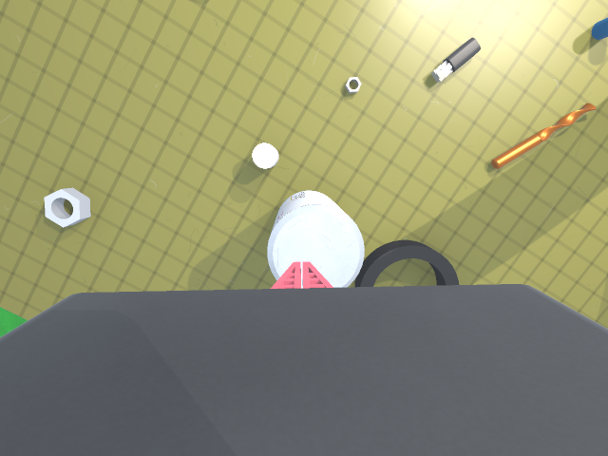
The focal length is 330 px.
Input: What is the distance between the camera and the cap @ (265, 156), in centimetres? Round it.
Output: 29 cm
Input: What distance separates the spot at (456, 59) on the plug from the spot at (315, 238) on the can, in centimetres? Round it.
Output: 22 cm
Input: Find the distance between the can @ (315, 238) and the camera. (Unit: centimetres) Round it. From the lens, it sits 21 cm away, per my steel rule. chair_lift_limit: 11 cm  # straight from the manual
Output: 21 cm
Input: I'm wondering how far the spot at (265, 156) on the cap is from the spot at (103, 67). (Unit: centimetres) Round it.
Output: 17 cm
